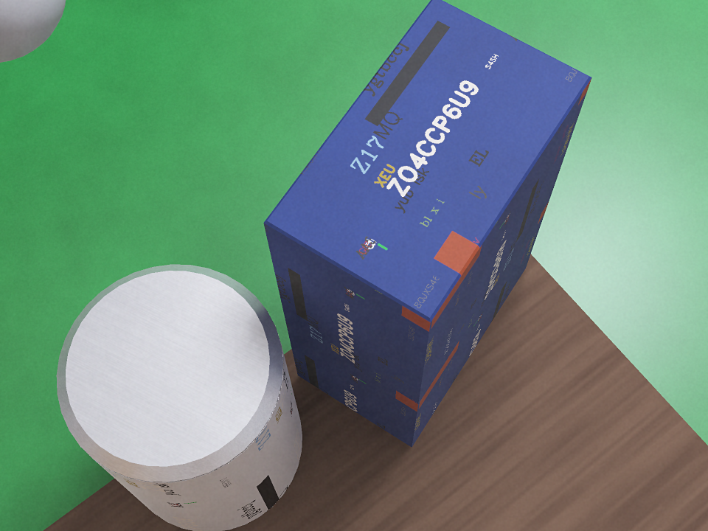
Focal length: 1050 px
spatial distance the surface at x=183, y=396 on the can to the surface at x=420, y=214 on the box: 10 cm
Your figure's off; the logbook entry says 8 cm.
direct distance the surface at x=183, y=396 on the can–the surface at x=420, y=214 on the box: 8 cm
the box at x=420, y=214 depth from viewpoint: 25 cm
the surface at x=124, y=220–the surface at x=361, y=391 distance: 12 cm
